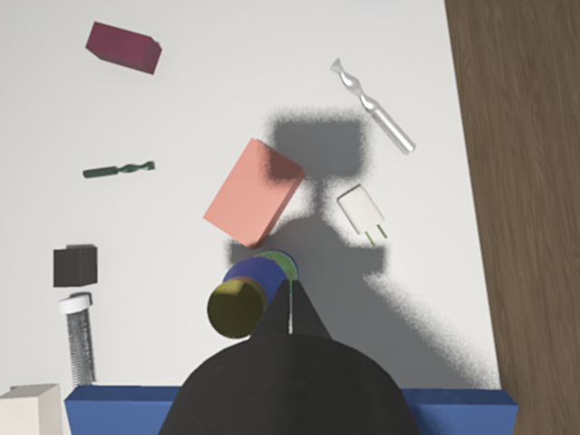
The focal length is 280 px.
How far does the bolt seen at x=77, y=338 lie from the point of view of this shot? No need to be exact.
about 28 cm
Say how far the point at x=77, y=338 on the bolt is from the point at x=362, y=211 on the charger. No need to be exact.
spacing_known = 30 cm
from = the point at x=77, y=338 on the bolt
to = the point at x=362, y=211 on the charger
30 cm
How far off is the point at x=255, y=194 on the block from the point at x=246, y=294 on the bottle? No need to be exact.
about 12 cm
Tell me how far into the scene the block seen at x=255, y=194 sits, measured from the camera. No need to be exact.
about 24 cm
